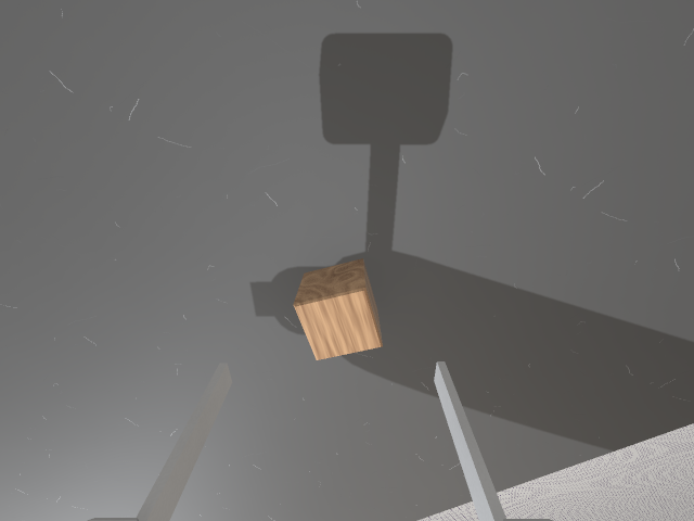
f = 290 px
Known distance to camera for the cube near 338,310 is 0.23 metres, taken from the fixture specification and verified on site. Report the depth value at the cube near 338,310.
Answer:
Depth: 0.23 metres.
